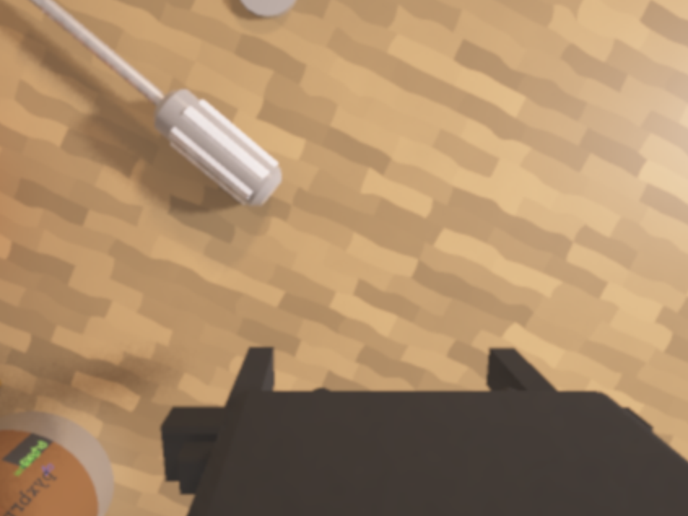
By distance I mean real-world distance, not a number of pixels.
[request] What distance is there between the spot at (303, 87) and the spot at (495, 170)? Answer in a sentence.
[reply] I get 8.6 centimetres.
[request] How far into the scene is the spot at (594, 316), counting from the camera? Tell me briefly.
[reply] Estimated at 19.7 centimetres.
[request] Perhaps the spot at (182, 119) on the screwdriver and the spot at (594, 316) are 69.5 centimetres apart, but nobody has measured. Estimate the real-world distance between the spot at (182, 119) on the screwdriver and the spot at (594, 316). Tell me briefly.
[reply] Roughly 19 centimetres.
